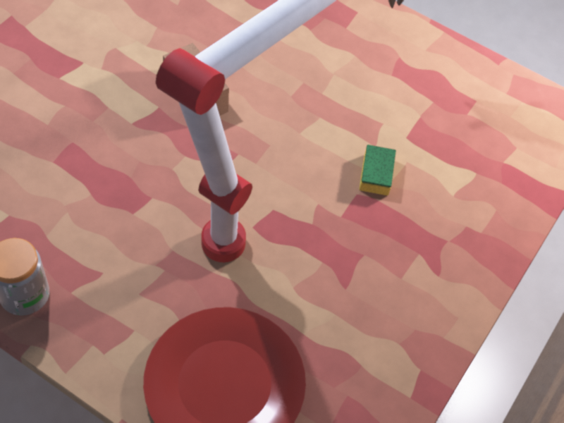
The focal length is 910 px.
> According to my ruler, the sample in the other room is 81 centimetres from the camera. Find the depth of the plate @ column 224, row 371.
approximately 149 centimetres
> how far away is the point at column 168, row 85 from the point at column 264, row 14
approximately 18 centimetres
